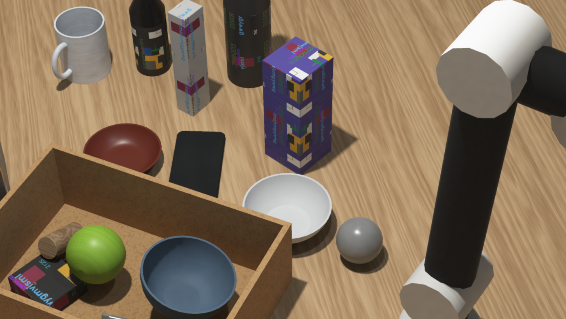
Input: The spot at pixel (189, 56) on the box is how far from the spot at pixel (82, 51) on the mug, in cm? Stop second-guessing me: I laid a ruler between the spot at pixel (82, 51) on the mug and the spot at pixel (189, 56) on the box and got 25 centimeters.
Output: 25
